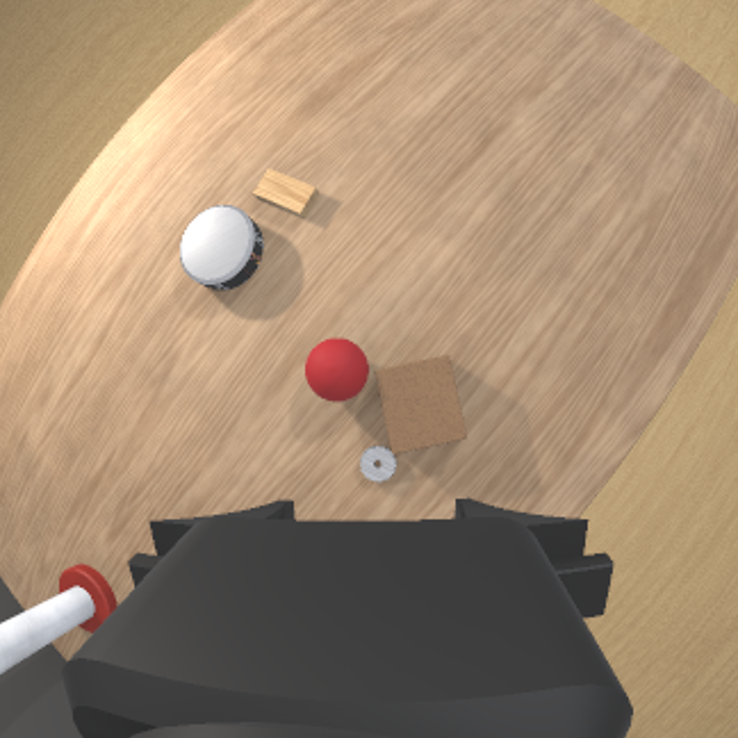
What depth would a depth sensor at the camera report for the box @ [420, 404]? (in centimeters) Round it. 38
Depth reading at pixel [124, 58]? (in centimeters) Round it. 142
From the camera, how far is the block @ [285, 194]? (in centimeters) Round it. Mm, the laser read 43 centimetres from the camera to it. 43
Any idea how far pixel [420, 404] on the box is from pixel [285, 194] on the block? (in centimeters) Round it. 25
